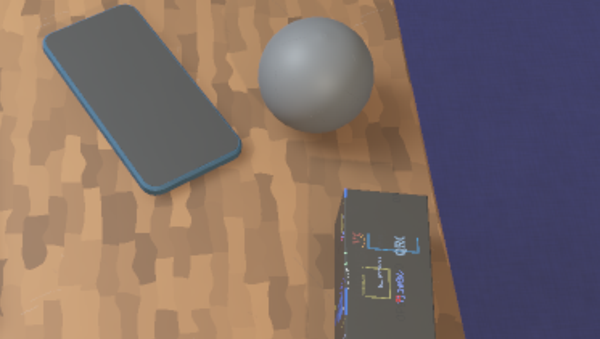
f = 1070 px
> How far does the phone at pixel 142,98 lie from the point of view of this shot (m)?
0.663 m
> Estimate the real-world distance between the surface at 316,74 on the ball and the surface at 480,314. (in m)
0.898 m
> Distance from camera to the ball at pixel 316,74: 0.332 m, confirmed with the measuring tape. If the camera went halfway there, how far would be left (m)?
0.166 m
